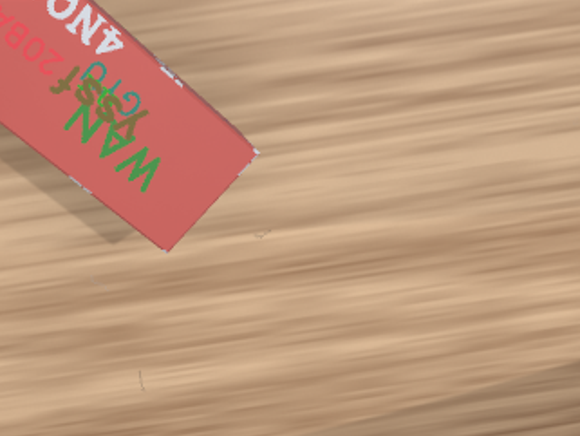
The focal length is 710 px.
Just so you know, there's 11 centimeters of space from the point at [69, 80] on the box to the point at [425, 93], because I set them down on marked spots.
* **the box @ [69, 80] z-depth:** 17 centimeters
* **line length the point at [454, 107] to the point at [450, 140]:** 1 centimeter
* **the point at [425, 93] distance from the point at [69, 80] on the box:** 11 centimeters
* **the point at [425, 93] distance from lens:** 23.1 centimeters
